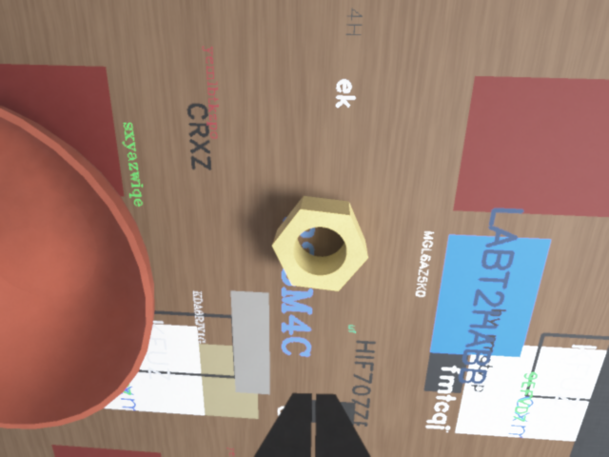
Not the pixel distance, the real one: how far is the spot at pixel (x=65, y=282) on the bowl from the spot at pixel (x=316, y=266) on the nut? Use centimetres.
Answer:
13.7
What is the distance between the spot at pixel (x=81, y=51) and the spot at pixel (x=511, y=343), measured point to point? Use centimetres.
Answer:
25.7
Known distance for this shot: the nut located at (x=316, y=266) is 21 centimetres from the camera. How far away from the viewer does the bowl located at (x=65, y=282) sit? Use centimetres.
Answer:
23.2
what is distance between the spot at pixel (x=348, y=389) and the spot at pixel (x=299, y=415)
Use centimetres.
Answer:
17.4
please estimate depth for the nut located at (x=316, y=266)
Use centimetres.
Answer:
21
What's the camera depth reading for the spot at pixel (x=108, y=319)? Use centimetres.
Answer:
22.8
